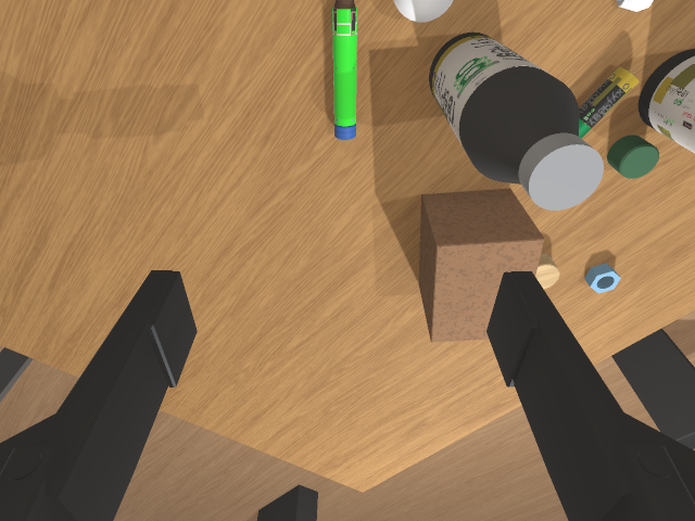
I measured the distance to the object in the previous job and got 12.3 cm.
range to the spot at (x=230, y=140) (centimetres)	35.3
